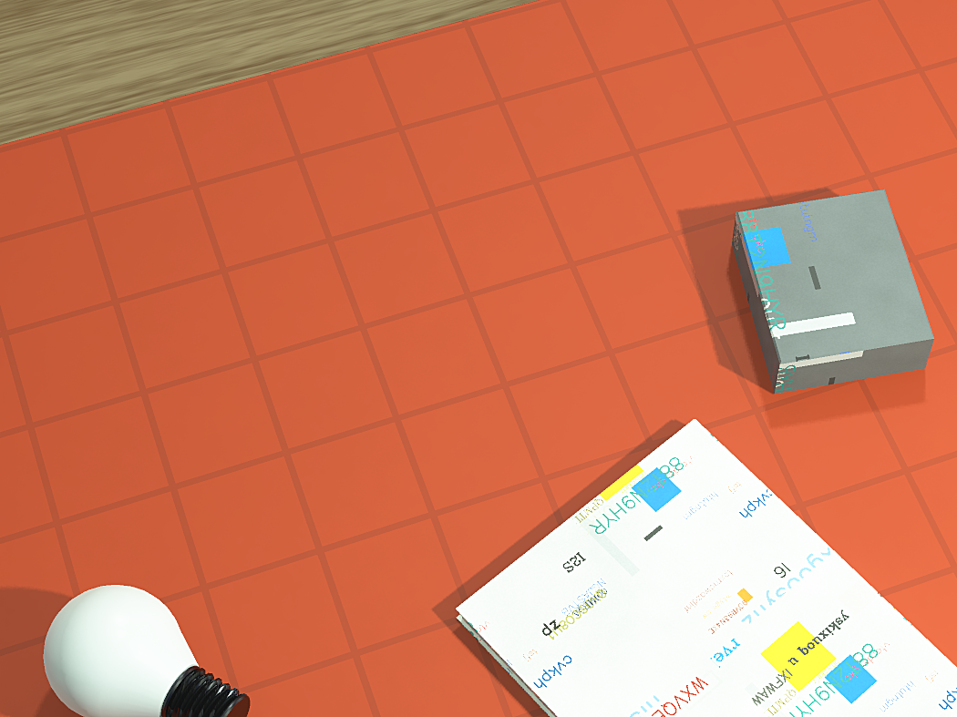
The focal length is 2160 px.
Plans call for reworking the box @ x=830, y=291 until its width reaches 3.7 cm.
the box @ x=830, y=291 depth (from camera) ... 97.8 cm
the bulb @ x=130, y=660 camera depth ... 85 cm
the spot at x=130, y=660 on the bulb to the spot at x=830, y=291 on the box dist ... 34.8 cm
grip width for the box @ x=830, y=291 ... 7.5 cm
